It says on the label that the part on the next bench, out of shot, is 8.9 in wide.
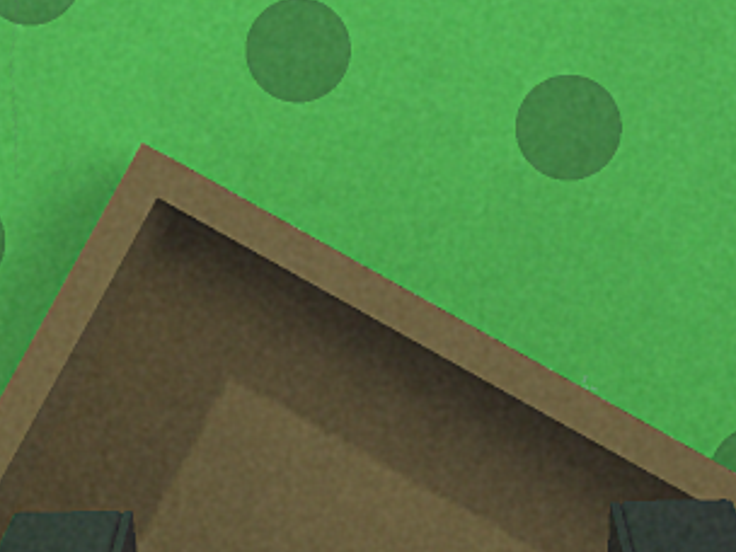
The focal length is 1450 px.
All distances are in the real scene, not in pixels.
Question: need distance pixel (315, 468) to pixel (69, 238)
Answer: 1.5 in

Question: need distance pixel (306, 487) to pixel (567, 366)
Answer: 1.3 in

